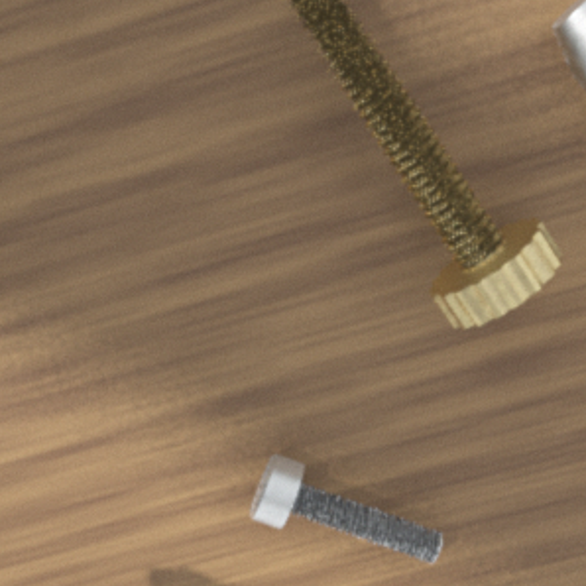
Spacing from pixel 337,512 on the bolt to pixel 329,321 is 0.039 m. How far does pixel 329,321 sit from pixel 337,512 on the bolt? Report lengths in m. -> 0.039 m
